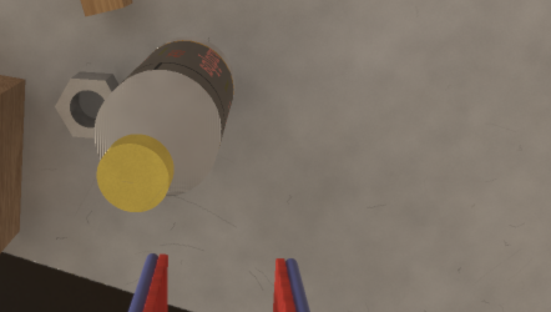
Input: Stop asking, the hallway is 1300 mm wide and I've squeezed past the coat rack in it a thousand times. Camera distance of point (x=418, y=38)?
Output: 408 mm.
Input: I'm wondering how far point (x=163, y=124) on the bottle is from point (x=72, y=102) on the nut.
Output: 156 mm.
